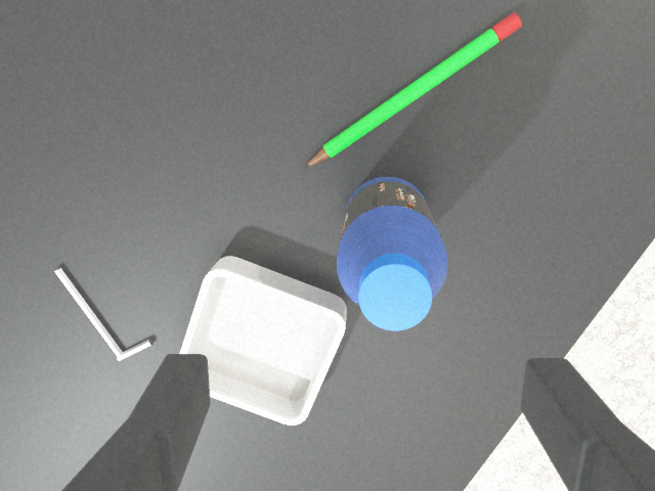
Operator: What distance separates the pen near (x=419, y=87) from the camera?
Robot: Somewhere near 29.4 centimeters.
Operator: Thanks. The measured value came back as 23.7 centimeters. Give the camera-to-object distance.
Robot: 23.7 centimeters.
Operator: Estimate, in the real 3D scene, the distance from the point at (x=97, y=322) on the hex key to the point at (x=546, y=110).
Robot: 26.4 centimeters
